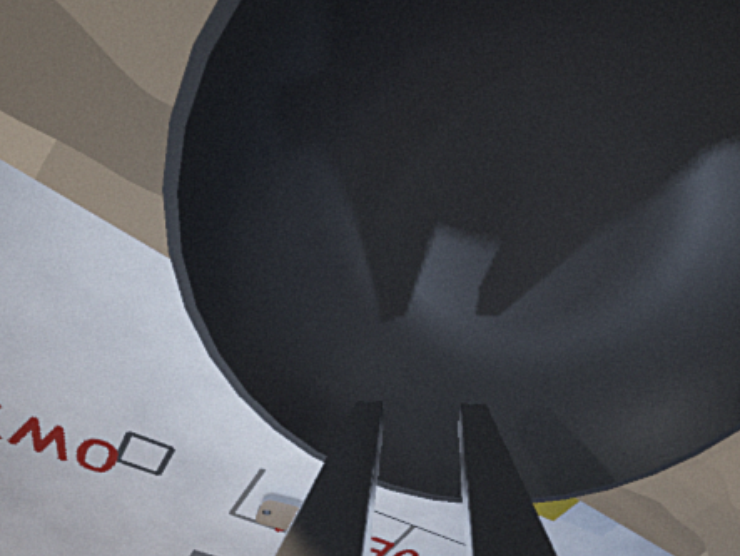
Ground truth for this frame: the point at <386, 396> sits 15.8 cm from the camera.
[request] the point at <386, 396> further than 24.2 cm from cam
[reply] No.
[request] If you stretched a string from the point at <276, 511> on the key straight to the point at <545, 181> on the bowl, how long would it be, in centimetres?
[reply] 17.2
